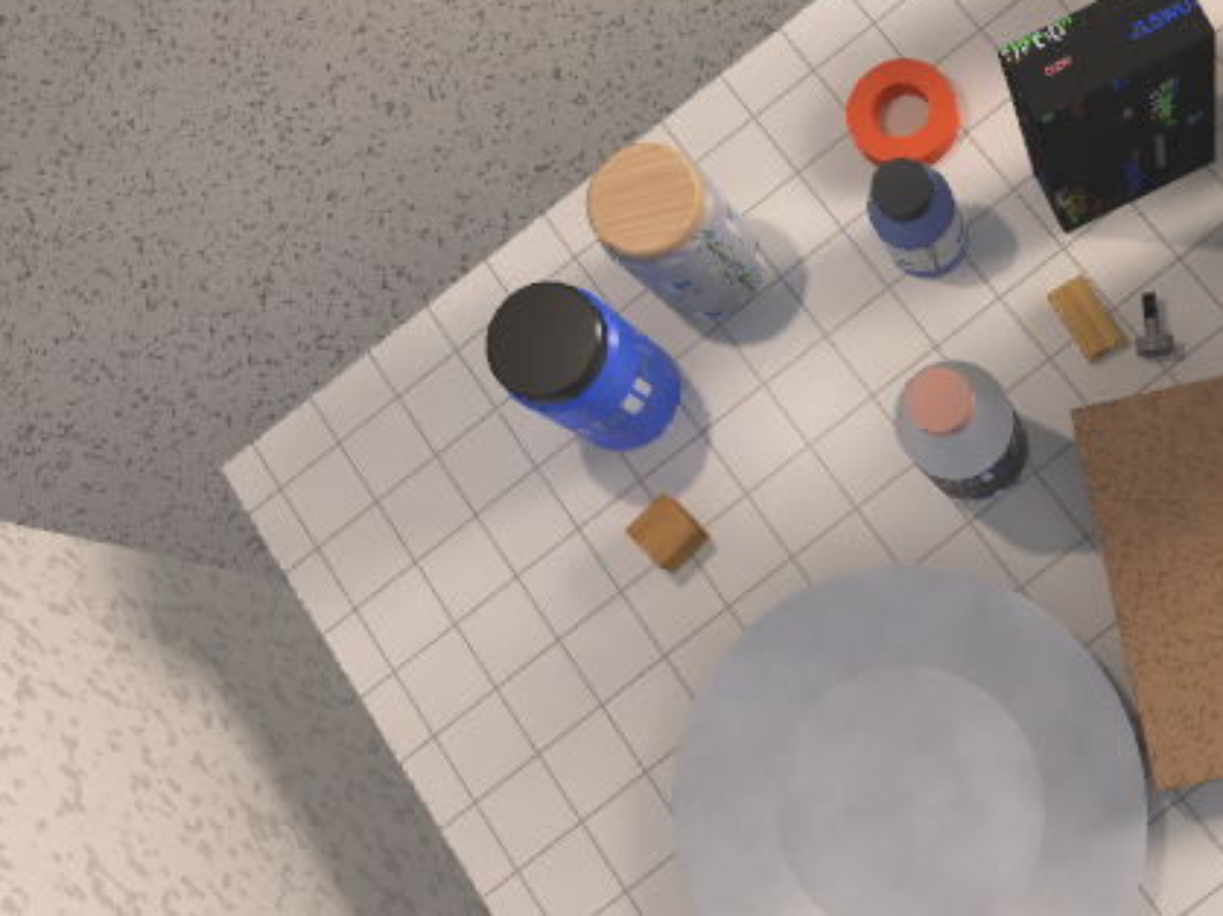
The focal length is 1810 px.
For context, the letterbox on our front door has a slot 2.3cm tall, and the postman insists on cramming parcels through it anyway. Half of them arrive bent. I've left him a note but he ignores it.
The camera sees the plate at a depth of 92cm.
